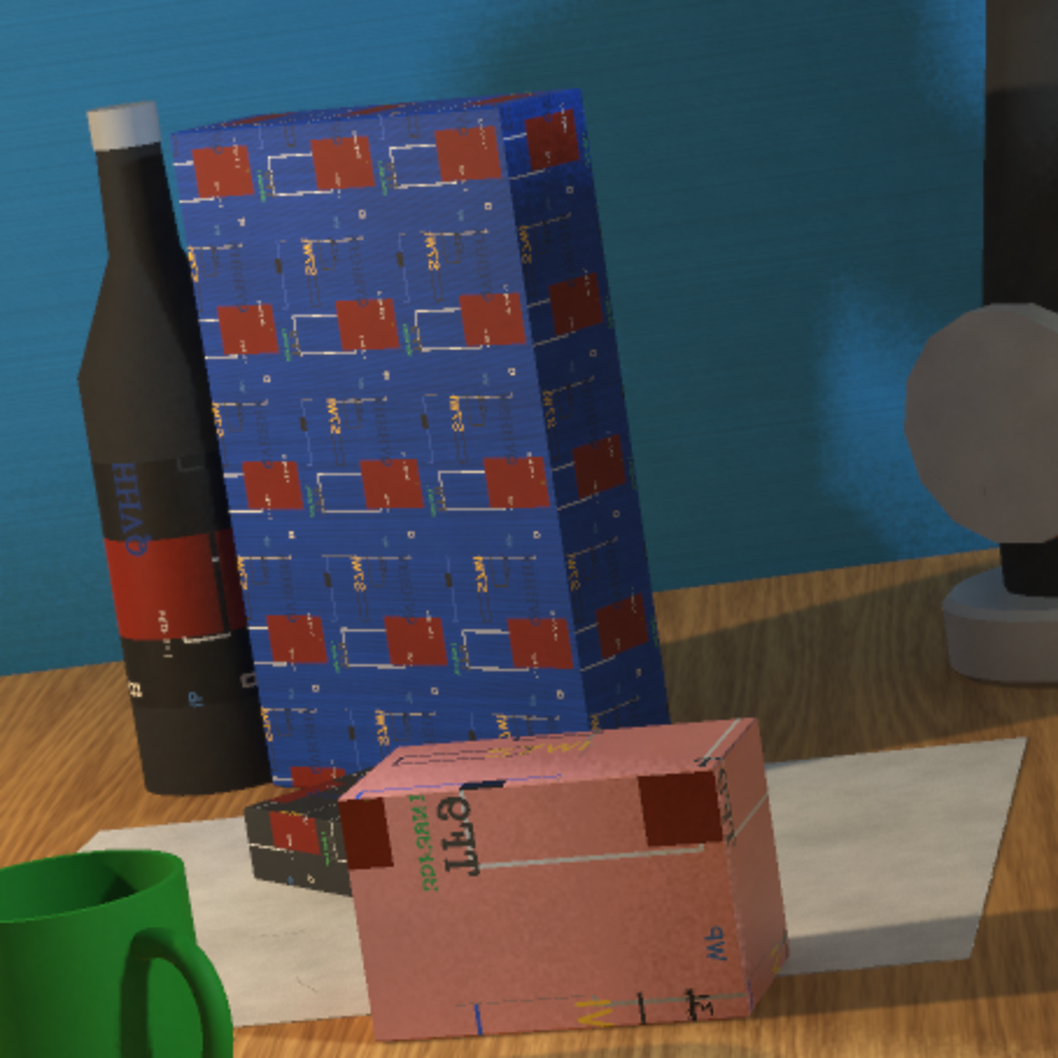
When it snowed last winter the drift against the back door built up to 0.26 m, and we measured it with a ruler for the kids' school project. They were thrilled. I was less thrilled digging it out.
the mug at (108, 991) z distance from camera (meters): 1.36
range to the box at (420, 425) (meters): 1.77
